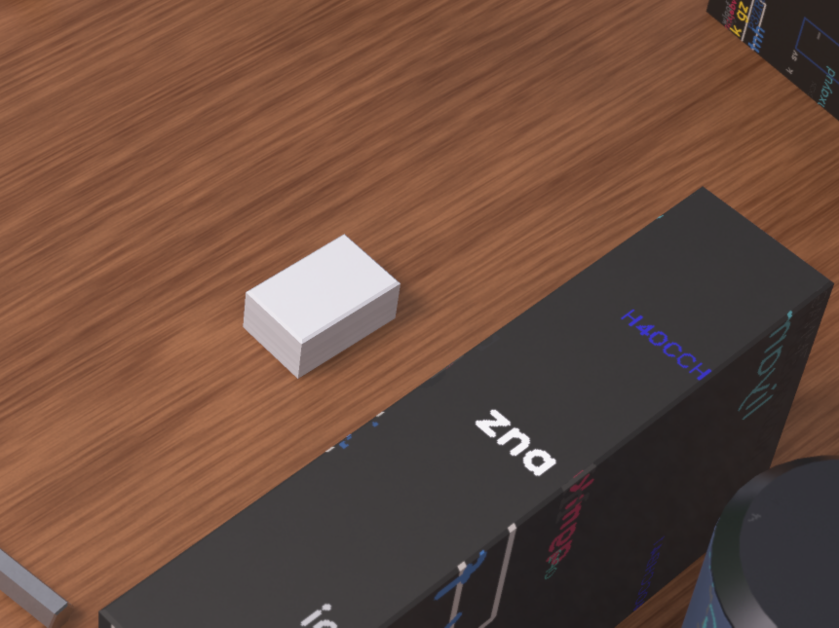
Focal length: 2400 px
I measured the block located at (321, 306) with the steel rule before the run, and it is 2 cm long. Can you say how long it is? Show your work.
Physical span ≈ 2.0 cm (as stated)
So the length is 2.0 cm.
